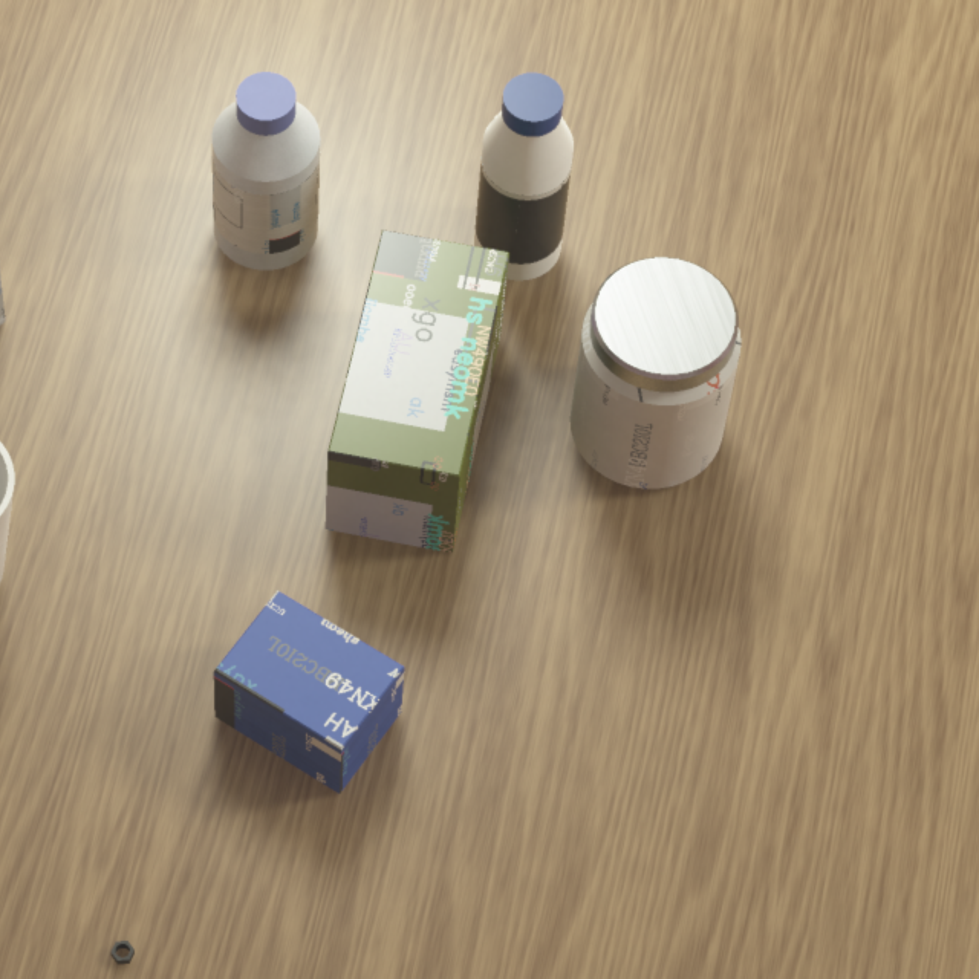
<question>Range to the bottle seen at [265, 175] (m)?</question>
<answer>around 1.8 meters</answer>
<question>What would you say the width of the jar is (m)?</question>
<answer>around 0.08 meters</answer>
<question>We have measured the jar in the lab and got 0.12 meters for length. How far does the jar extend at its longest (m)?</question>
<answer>0.12 meters</answer>
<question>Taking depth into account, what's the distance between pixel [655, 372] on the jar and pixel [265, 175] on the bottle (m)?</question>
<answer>around 0.23 meters</answer>
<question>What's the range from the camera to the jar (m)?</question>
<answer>around 1.72 meters</answer>
